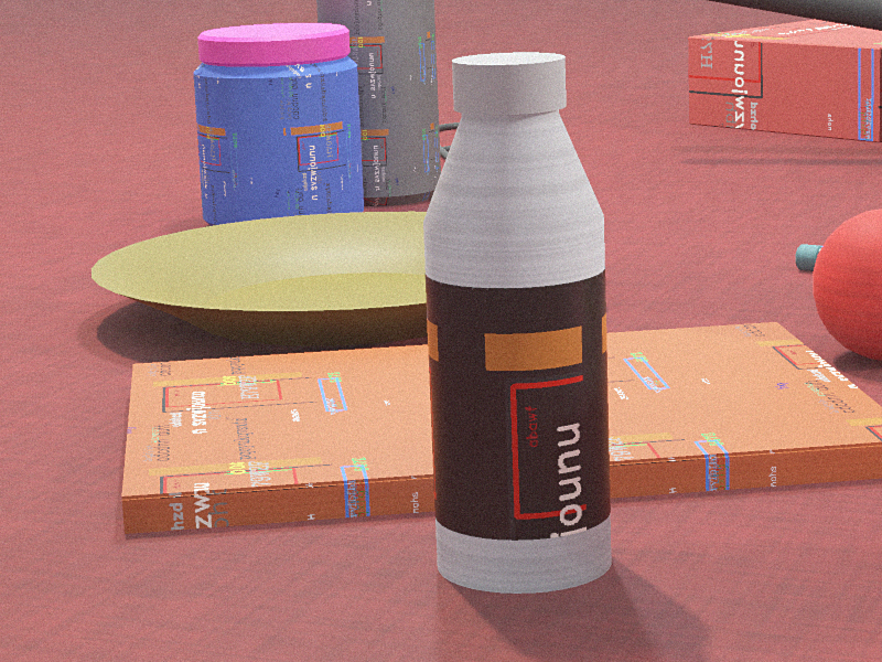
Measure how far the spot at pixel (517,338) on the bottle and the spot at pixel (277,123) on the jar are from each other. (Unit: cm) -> 54.4
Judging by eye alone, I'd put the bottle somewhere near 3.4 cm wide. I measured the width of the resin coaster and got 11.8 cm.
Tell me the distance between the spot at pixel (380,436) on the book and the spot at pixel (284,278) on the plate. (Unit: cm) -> 29.9
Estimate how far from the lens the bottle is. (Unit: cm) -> 56.4
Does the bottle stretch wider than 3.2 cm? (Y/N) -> Y.
